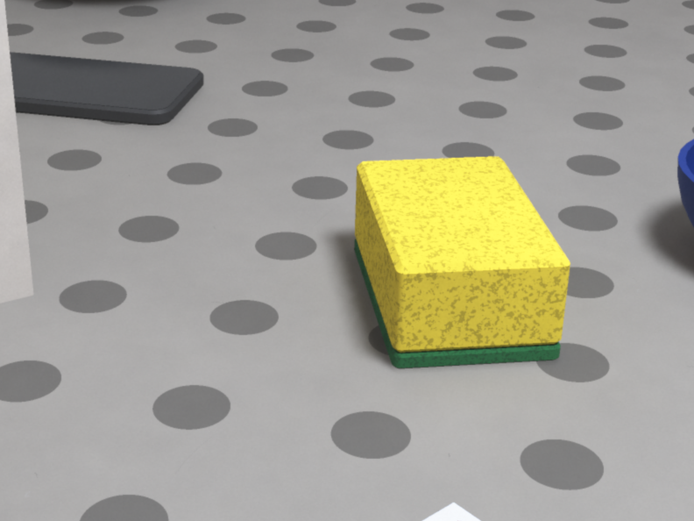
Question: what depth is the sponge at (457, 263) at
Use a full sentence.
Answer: Relative to the camera, the sponge at (457, 263) sits at a depth of 40.6 centimetres.

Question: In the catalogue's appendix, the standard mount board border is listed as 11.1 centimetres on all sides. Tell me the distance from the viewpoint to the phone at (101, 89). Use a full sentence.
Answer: The z-distance from the camera to the phone at (101, 89) is 63.2 centimetres.

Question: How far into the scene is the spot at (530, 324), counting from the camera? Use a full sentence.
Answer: The depth of the spot at (530, 324) is 41.9 centimetres.

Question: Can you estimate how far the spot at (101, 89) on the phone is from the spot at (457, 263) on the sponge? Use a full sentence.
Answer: Between the spot at (457, 263) on the sponge and the spot at (101, 89) on the phone, the distance is 29.3 centimetres.

